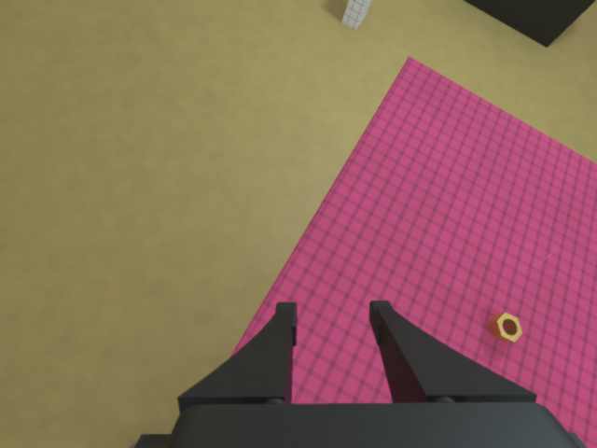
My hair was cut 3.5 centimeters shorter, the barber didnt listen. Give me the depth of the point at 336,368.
24 centimeters
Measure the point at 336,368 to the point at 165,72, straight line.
150 centimeters
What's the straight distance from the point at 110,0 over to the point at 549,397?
195 centimeters
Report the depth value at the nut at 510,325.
27 centimeters
